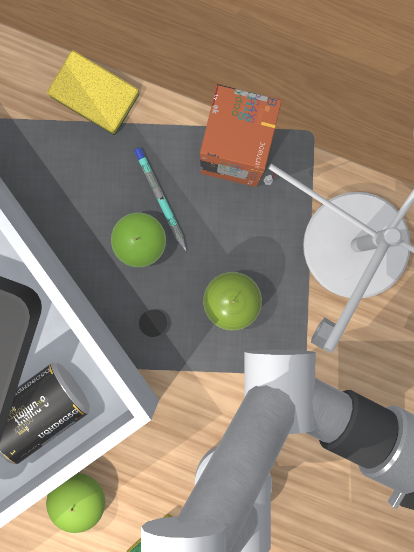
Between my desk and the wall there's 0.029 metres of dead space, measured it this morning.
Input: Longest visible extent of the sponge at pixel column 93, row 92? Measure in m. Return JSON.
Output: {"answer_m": 0.096}
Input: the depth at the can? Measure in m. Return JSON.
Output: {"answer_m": 1.079}
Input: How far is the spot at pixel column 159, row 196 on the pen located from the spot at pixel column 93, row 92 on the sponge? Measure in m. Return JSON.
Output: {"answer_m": 0.148}
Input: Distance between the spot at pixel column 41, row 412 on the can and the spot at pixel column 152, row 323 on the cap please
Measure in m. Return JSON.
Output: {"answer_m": 0.171}
